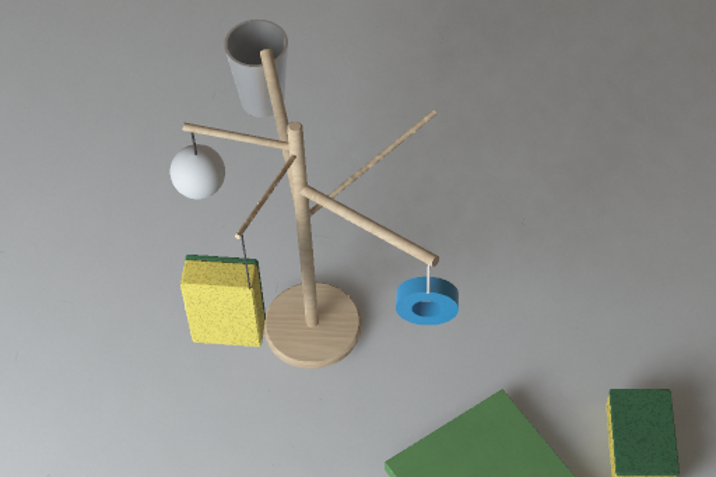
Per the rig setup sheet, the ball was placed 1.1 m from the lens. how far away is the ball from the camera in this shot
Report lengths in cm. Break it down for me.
Distance from the camera ~ 110.0 cm (given)
No estimate is needed, so the answer is 110.0 cm.
